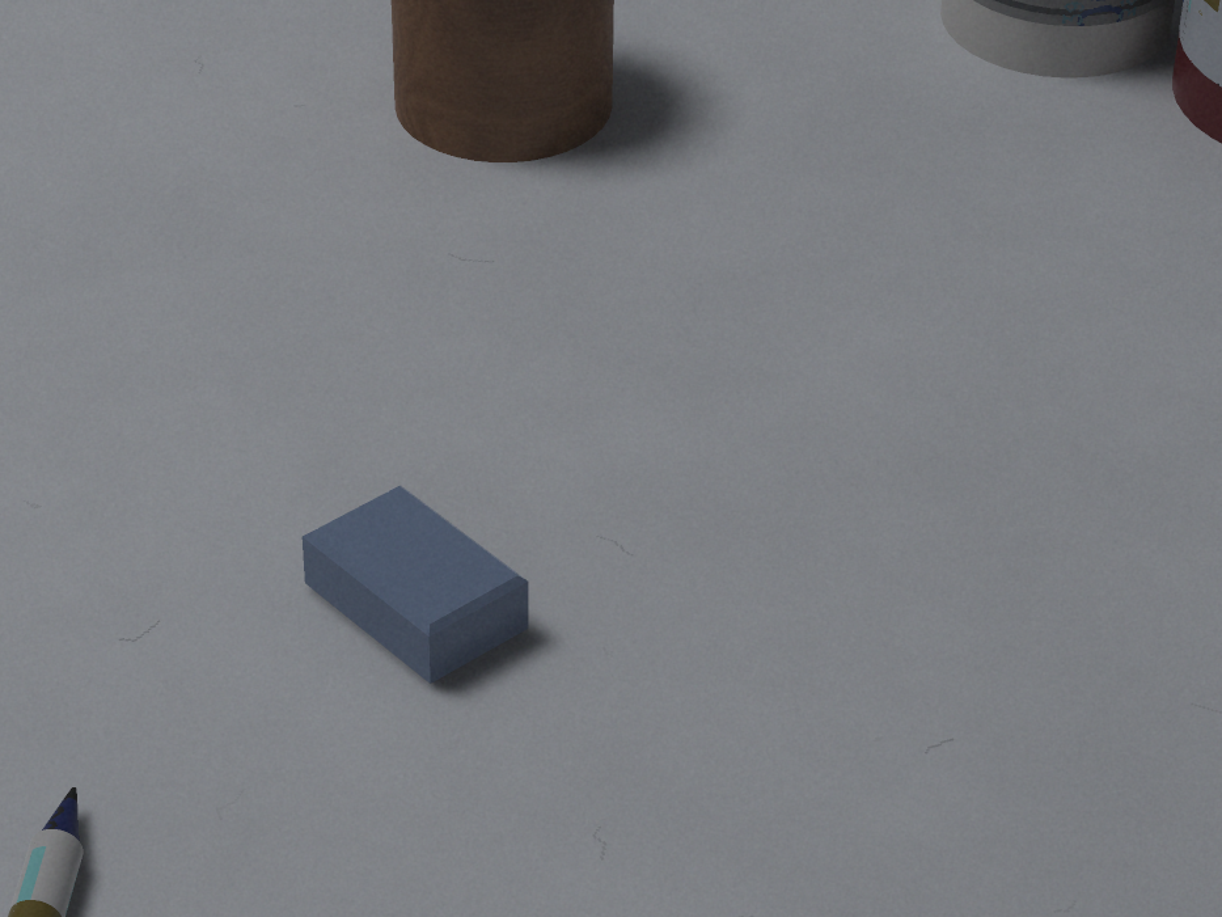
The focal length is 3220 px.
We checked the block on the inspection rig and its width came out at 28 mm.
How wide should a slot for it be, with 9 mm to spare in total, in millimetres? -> 37 mm
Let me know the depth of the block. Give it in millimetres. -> approximately 639 mm
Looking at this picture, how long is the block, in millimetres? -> approximately 42 mm
